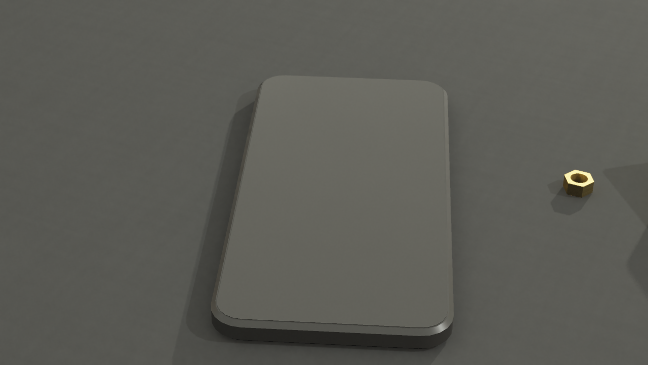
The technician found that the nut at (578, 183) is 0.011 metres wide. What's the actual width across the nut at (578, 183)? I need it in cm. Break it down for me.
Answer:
Actual size = 1.1 cm (your figure)
There's nothing to calculate: the width is 1.1 cm.
